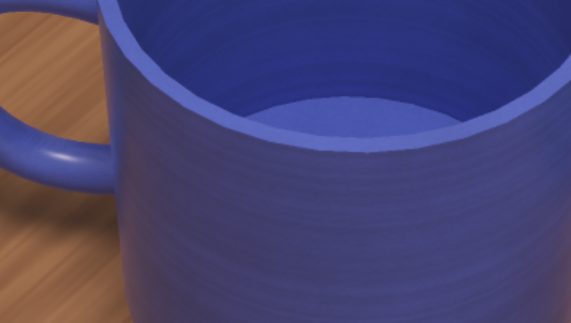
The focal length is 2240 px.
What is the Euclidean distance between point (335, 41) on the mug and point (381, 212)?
0.096 m
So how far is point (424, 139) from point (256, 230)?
0.035 m
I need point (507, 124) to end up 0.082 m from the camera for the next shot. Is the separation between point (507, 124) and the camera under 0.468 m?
Yep
